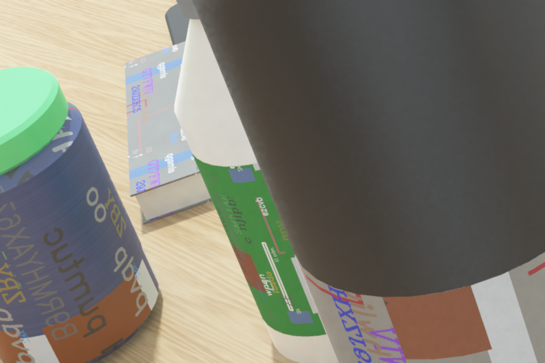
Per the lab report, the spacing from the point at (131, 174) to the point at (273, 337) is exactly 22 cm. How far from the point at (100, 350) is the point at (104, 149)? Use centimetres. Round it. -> Approximately 26 cm
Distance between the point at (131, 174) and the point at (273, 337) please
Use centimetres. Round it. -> 22 cm
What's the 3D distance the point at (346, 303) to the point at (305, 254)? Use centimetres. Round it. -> Approximately 2 cm
